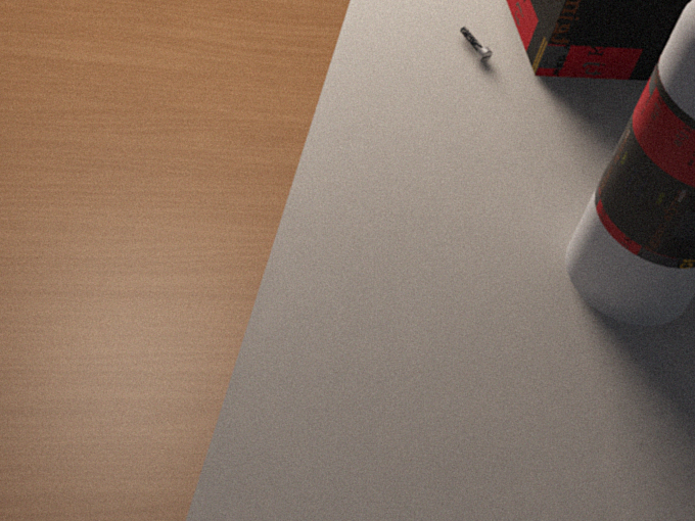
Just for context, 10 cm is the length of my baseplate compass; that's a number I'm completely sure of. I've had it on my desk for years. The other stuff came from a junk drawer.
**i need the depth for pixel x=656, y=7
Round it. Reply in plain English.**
The distance between the lens and pixel x=656, y=7 is 65 cm.

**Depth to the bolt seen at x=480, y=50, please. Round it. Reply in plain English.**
The camera is separated from the bolt seen at x=480, y=50 by 66 cm.

